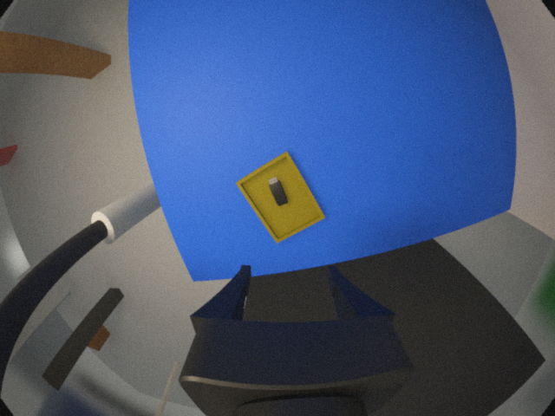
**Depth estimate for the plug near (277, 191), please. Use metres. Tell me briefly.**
The depth is 0.359 meters.

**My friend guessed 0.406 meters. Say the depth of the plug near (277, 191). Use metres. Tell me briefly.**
I'd estimate 0.359 meters.

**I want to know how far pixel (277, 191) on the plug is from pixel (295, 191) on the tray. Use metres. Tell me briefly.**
Straight line: 0.032 meters.

